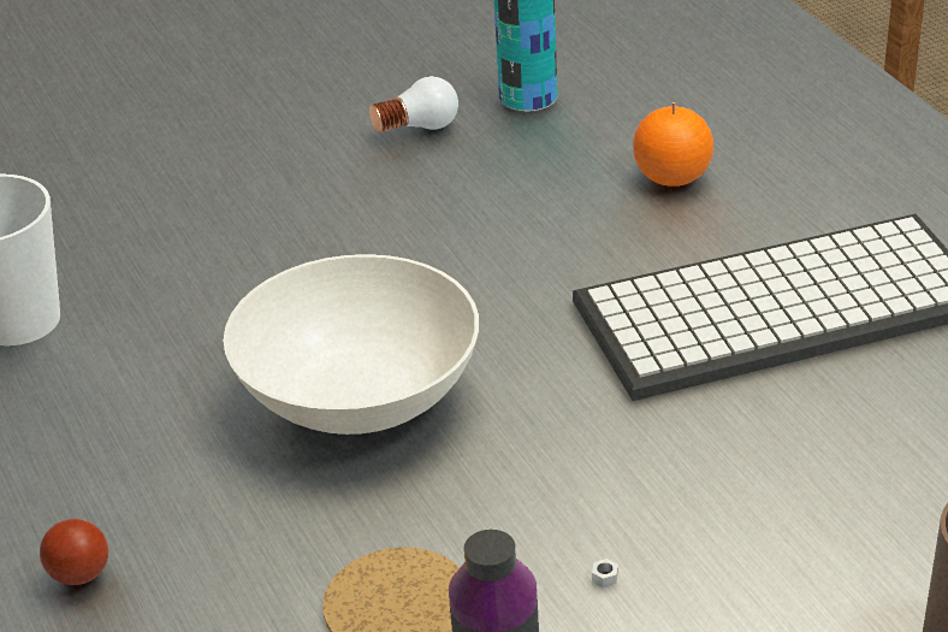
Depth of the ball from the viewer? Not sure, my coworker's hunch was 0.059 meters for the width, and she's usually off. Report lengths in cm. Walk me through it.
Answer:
Actual span: about 4.1 cm
Edges: (40, 551), (107, 551)
Span in the image = 107 - 40 = 67 px
Focal length: about 1800 px
Depth = focal length * actual span / span in the image = 1800 * 4.1 / 67 = 110.1 cm
